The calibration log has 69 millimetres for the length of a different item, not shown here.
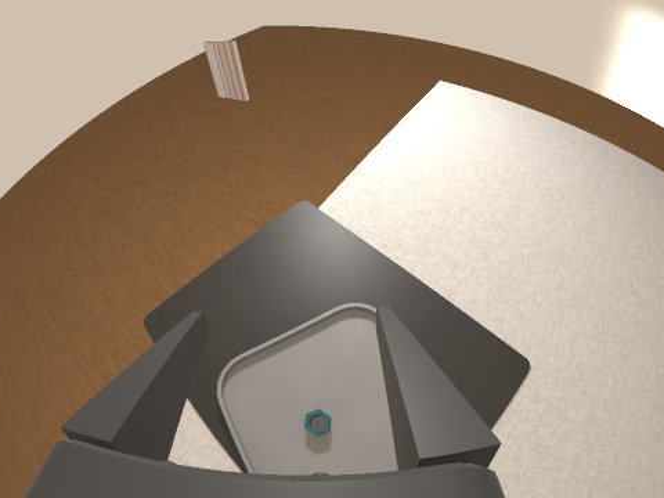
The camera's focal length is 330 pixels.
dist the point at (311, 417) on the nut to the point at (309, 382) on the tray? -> 44 millimetres.
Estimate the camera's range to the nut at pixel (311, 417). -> 316 millimetres.
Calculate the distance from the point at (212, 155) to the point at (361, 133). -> 1120 millimetres.
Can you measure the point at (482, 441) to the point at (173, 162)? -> 2678 millimetres.
